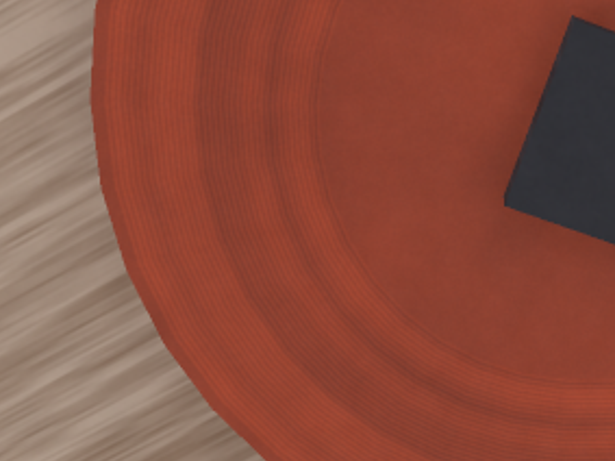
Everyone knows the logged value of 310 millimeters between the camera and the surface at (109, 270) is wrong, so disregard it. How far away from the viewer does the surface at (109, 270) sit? Around 318 millimeters.
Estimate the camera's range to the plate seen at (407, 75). It's 289 millimeters away.
